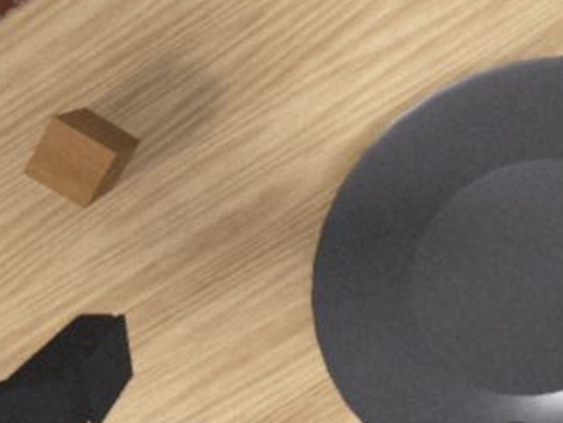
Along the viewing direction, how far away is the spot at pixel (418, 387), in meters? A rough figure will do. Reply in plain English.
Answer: The depth of the spot at pixel (418, 387) is 0.25 meters.
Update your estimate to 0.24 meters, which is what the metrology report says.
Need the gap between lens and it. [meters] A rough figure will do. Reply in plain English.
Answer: Measured from the camera, the spot at pixel (418, 387) is 0.24 meters away.
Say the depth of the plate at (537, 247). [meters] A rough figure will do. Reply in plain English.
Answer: The plate at (537, 247) is at a depth of 0.22 meters.
